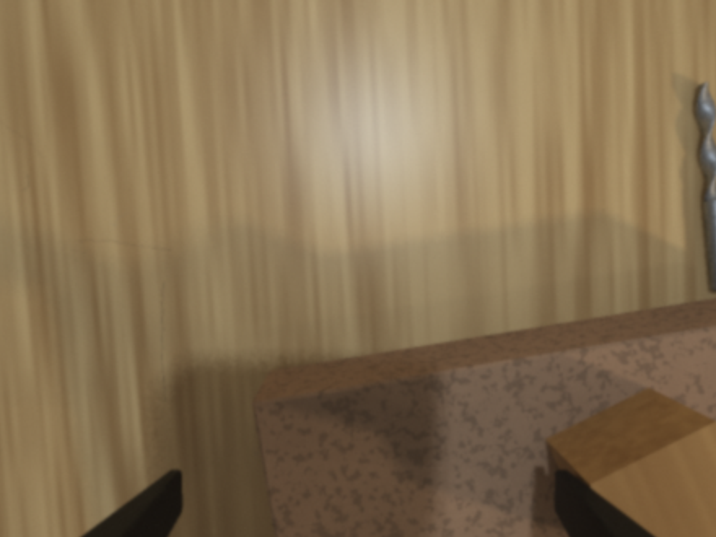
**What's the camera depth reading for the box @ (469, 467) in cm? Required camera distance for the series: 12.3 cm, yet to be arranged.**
16 cm.

